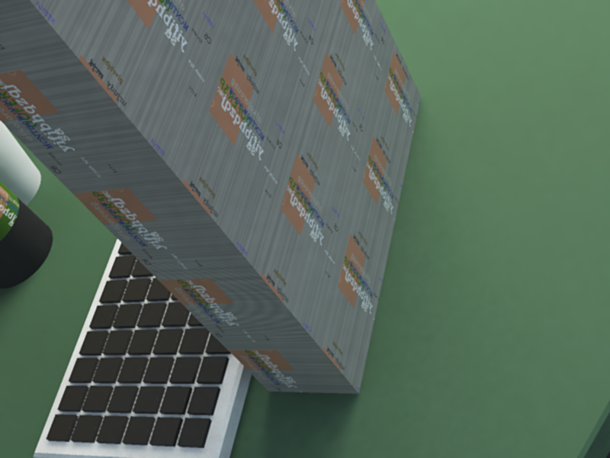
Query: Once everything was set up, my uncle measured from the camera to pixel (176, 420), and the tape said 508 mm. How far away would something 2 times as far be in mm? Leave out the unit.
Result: 1016
